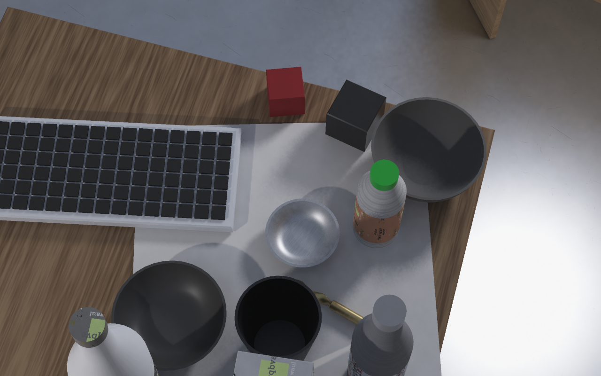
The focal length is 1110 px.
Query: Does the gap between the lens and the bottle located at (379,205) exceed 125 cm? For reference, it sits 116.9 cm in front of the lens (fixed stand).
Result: Nope.
